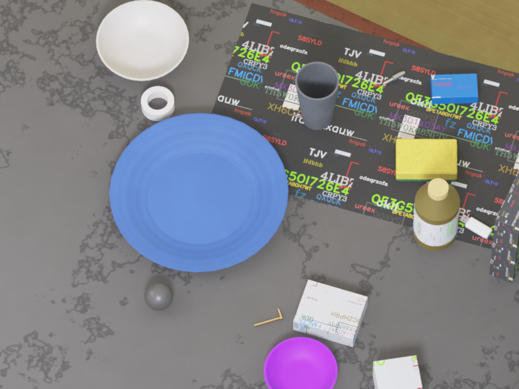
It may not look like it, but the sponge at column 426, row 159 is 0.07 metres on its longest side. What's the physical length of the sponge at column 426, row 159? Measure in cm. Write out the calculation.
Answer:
Real size = 7.0 cm (your figure)
Answer: 7.0 cm
